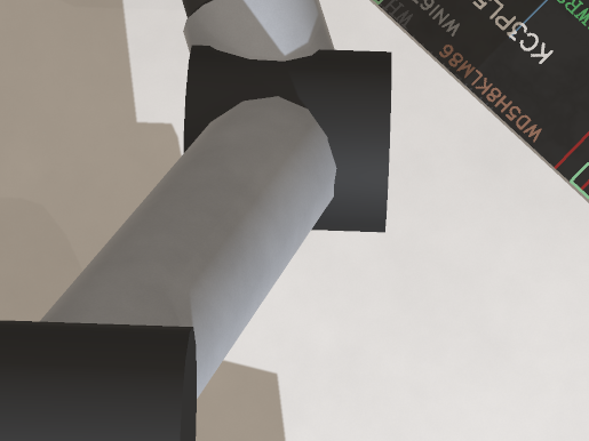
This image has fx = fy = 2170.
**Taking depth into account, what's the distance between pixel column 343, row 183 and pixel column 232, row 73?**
Approx. 7.5 cm.

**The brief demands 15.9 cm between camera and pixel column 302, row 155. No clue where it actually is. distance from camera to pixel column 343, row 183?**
Approx. 103.6 cm.

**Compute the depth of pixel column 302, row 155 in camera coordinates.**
Approx. 100.4 cm.

